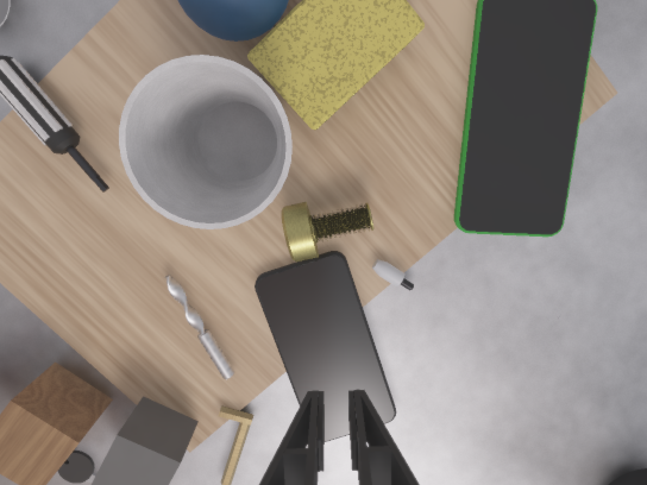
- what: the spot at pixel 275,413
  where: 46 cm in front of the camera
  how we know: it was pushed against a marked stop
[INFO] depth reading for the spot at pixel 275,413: 46 cm
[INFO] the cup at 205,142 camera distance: 39.2 cm
